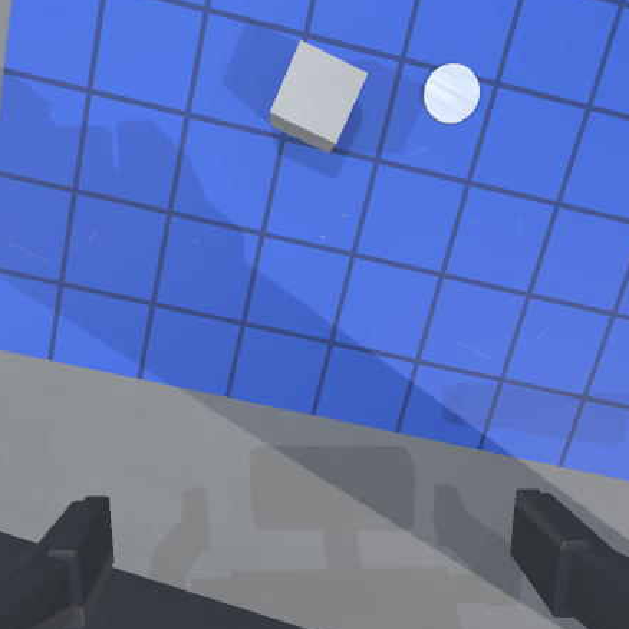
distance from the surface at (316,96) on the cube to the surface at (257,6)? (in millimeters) 58
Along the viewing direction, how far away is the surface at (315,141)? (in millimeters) 221
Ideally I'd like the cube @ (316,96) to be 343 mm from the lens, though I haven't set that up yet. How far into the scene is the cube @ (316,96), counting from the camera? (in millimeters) 202
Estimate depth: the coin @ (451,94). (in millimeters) 233
